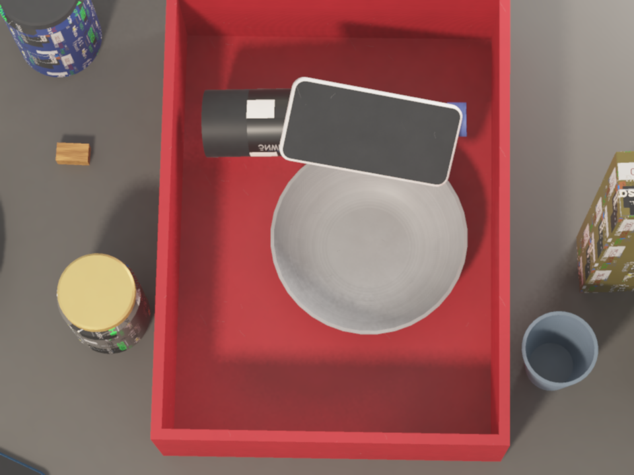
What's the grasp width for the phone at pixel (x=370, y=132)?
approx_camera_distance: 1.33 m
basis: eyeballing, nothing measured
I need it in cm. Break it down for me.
Depth ≈ 184.8 cm
Endpoints: (363, 173), (378, 91)
Apparent size = √((378 - 363)² + (173 - 91)²) = 83 px
Focal length ≈ 2130 px
Actual size = depth · apparent size / focal length = 184.8 · 83 / 2130 = 7.2 cm
